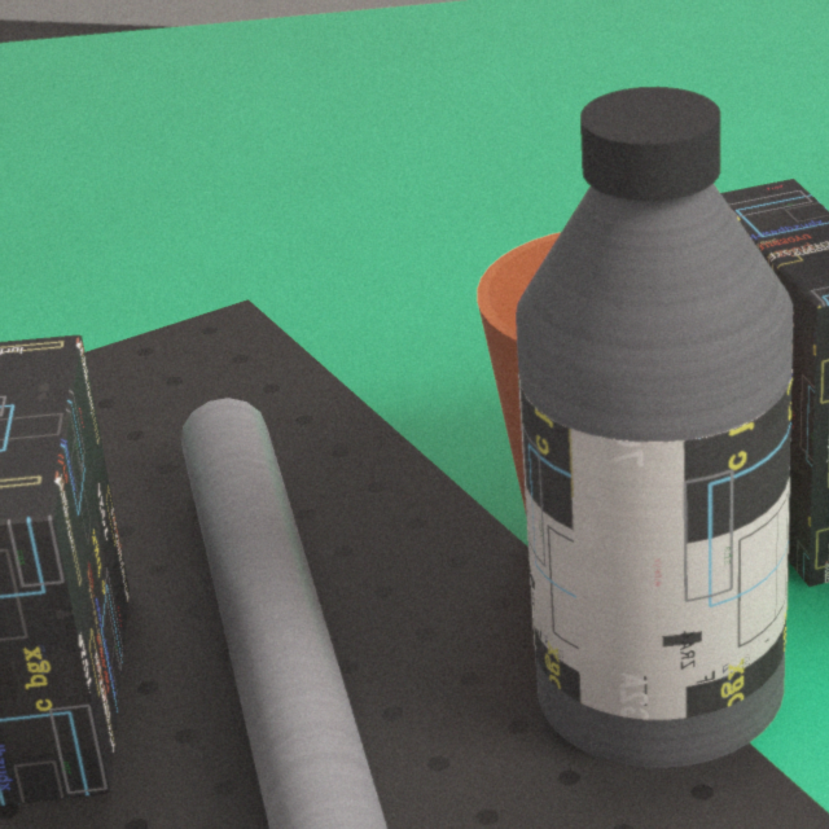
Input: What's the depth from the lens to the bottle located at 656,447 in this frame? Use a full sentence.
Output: The camera sees the bottle located at 656,447 at a depth of 17.7 inches.
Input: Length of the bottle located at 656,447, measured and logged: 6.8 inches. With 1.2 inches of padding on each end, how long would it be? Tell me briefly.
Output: That would be 9.2 inches.
